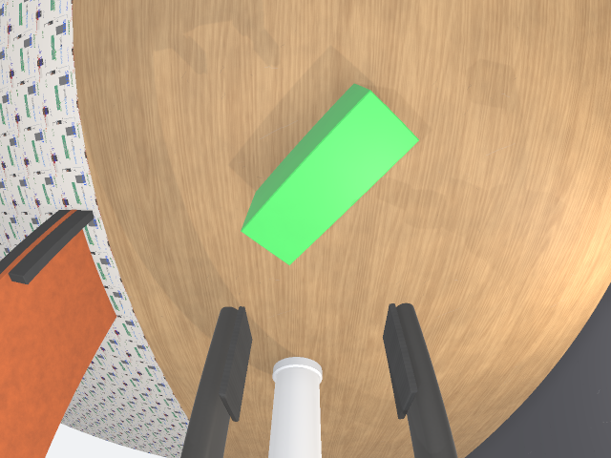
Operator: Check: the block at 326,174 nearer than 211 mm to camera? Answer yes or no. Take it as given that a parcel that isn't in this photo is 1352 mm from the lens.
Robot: no
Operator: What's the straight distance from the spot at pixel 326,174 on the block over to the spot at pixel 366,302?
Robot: About 258 mm.
